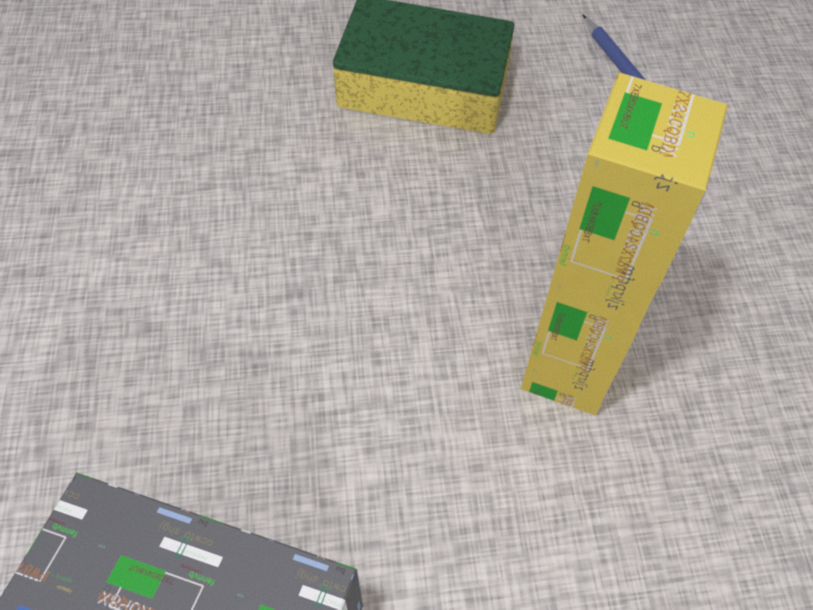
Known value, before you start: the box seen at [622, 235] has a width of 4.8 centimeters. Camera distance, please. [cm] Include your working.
Real size ≈ 4.8 cm (your figure)
Endpoints: (565, 231), (670, 262)
Apparent size = √((670 - 565)² + (262 - 231)²) = 109 px
Focal length ≈ 810 px
Distance = focal length × real size / apparent size = 810 × 4.8 / 109 = 35.7 cm
